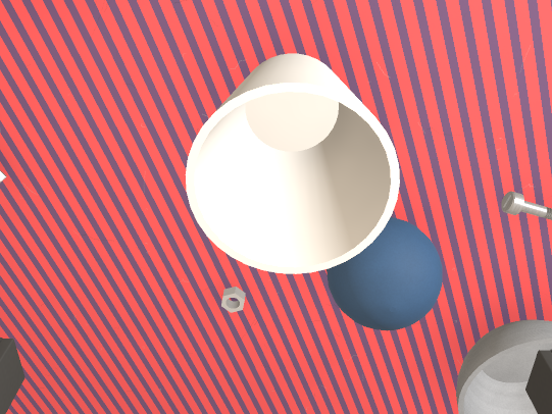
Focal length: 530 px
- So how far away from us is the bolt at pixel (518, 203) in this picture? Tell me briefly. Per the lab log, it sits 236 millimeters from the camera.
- That's 236 millimeters.
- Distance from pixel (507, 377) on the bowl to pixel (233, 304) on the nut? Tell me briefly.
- It comes to 155 millimeters.
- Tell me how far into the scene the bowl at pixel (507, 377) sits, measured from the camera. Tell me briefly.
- Depth: 294 millimeters.
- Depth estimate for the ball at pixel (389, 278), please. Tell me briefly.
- It's 212 millimeters away.
